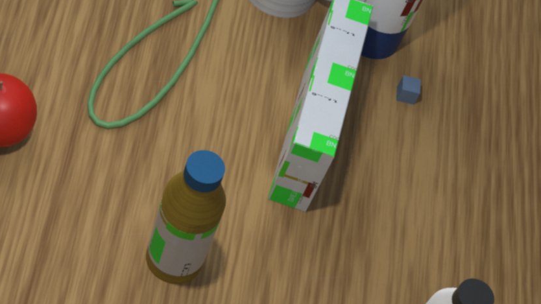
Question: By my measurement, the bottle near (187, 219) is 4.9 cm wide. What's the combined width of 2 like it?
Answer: 9.8 cm

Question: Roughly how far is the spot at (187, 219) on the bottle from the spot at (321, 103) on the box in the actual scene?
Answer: 18.3 cm

